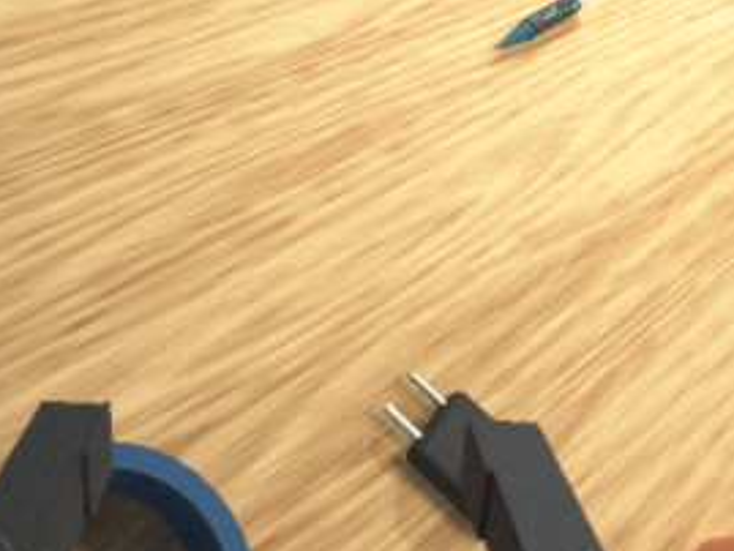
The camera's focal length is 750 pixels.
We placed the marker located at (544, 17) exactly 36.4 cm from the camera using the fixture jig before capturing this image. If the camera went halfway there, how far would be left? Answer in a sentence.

That would be 18.2 cm.

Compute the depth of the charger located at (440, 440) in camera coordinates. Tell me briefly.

Depth: 25.1 cm.

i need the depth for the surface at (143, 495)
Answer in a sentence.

That's 20.7 cm.

